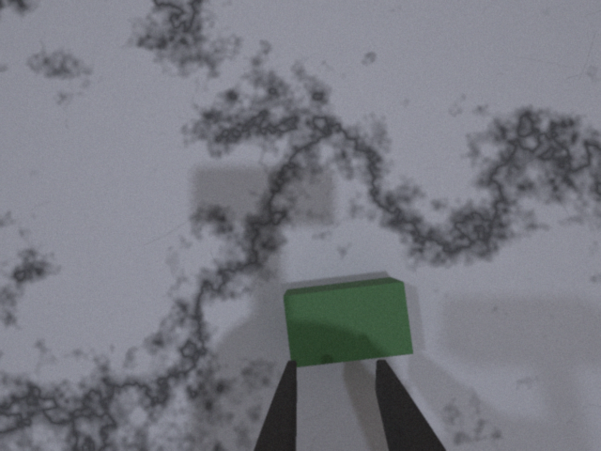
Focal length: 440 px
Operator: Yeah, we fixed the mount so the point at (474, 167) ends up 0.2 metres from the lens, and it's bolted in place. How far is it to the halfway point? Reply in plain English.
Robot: It works out to 0.1 metres.
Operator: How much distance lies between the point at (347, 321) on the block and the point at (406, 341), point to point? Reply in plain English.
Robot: Straight line: 0.024 metres.
